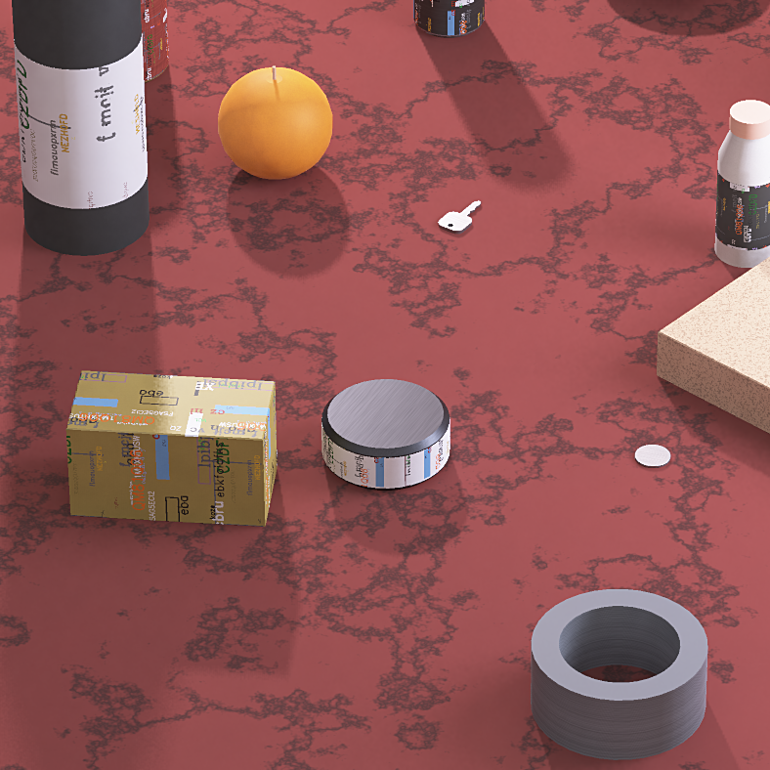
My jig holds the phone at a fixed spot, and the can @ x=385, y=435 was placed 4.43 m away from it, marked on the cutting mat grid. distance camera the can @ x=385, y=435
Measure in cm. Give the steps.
Distance ~ 443.0 cm (given)
No estimate is needed, so the answer is 443.0 cm.
